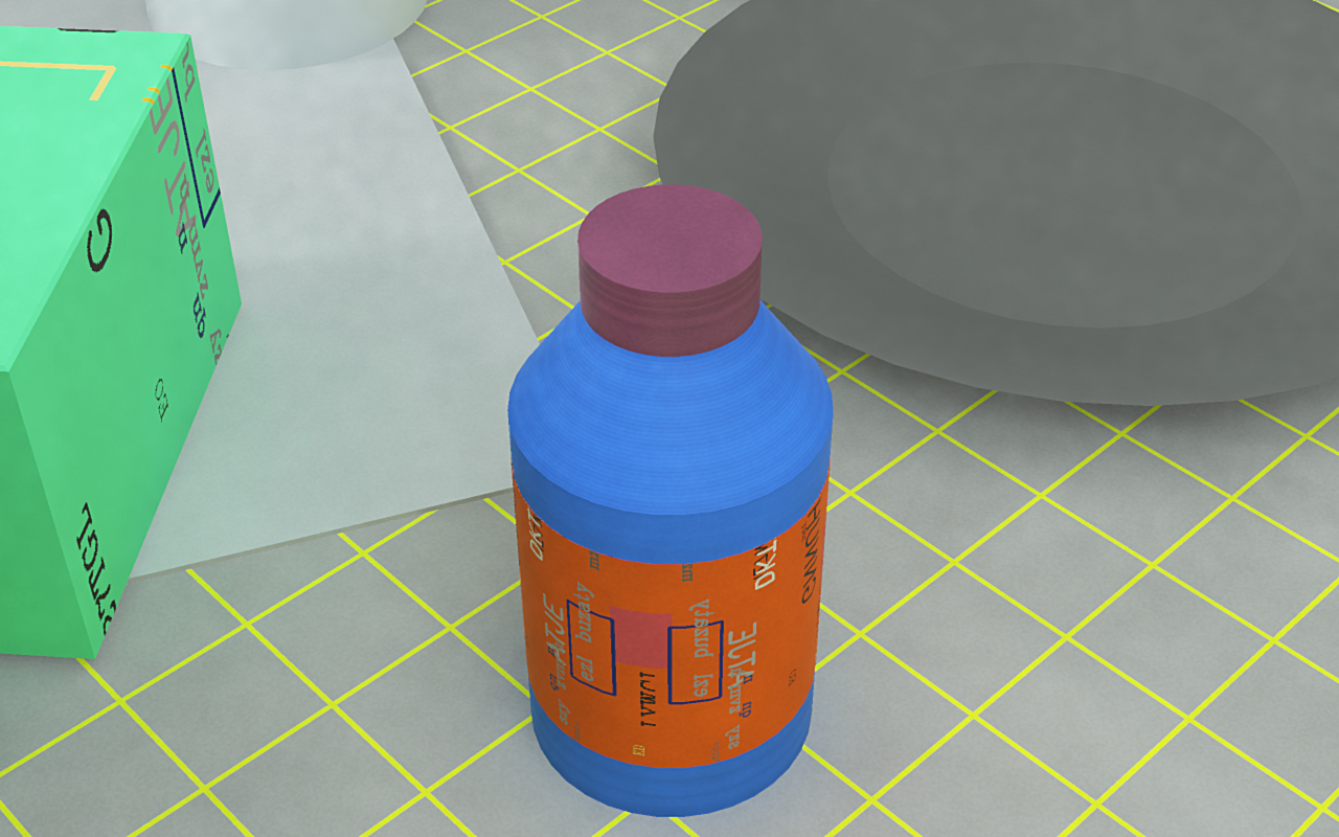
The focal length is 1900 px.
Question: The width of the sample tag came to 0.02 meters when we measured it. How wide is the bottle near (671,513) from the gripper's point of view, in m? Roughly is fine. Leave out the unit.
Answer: 0.05

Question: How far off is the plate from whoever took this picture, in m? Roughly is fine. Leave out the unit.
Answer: 0.52

